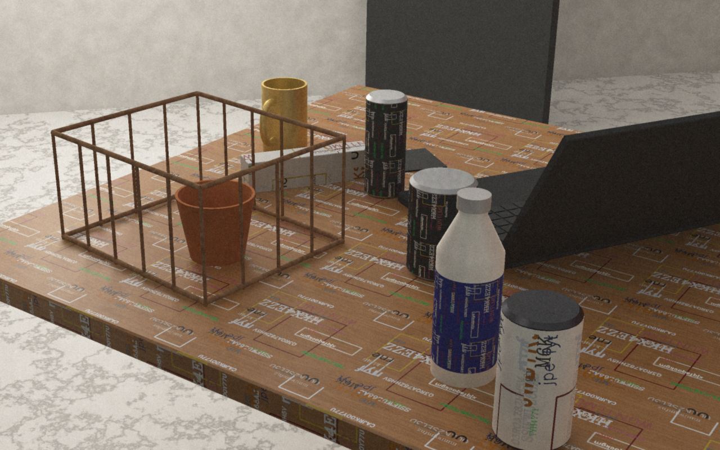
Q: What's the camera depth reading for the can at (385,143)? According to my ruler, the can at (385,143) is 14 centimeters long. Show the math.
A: Physical size ≈ 14.0 cm (as stated)
Edges: (384, 198), (386, 89)
Apparent size = √((386 - 384)² + (198 - 89)²) = 109 px
Focal length ≈ 1070 px
Depth = focal length × physical size / apparent size = 1070 × 14.0 / 109 = 137.4 cm
